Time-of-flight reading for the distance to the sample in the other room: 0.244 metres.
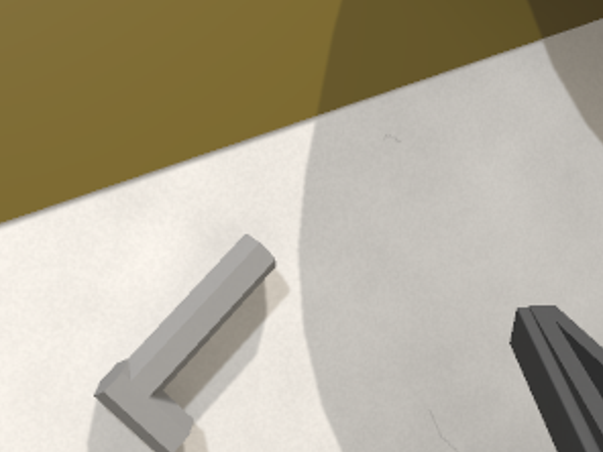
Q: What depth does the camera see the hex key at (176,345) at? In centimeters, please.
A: 14.4cm
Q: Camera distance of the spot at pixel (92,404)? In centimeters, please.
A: 14.8cm
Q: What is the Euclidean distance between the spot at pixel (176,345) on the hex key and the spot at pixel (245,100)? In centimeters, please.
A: 4.8cm
